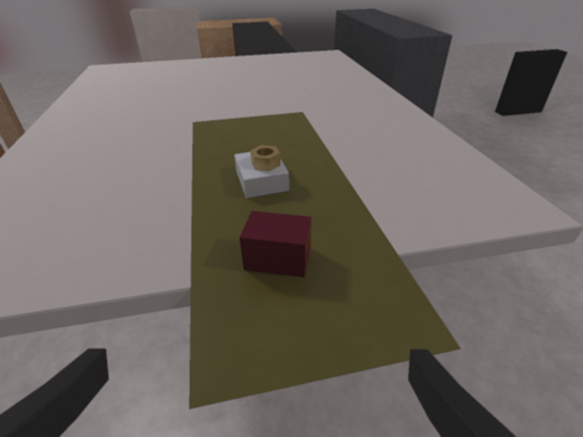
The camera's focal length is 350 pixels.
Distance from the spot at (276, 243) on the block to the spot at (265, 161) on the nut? 17 cm
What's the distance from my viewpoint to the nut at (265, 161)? 49 cm
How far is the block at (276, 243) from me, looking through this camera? 36 cm
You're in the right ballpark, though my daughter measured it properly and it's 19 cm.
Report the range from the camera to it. 19 cm
